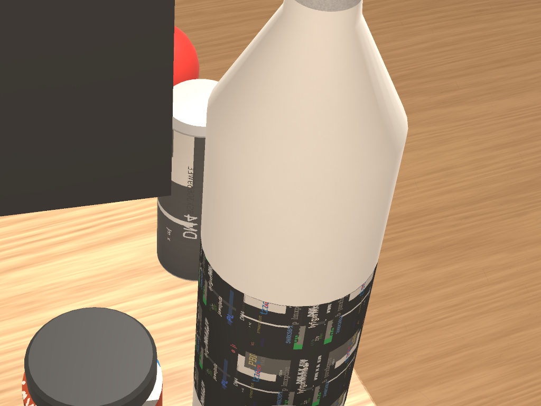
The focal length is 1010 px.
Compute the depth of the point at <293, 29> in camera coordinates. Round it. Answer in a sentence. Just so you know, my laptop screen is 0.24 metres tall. It's 0.39 metres away.
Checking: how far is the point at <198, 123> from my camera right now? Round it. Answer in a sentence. Its depth is about 0.58 metres.
